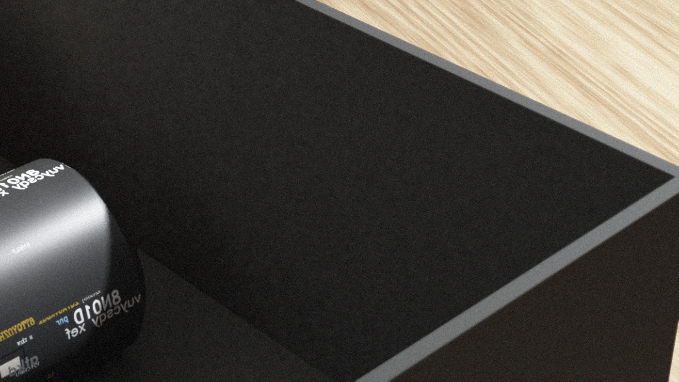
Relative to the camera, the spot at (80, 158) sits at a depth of 69.8 centimeters.
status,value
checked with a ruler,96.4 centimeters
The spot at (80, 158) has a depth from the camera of 96.4 centimeters.
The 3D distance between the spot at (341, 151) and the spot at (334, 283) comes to 8.7 centimeters.
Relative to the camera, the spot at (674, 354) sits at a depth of 87.2 centimeters.
